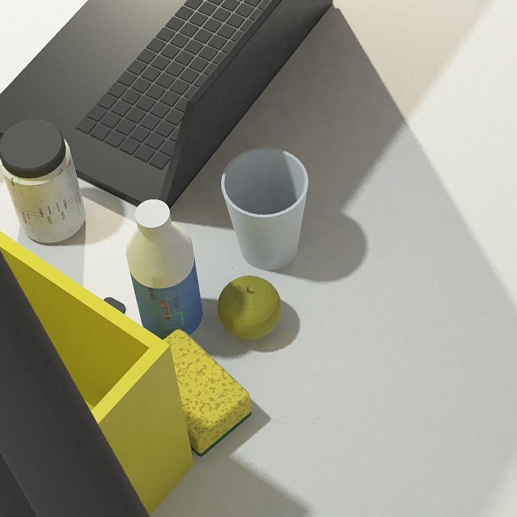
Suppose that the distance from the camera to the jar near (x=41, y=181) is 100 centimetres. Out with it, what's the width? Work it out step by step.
Distance ≈ 100.0 cm (as stated)
Edge pixels: (9, 192), (75, 170)
Apparent size = √((75 − 9)² + (192 − 170)²) = 70 px
Focal length ≈ 1310 px
Actual size = distance × apparent size ÷ focal length = 100.0 × 70 ÷ 1310 = 5.3 cm
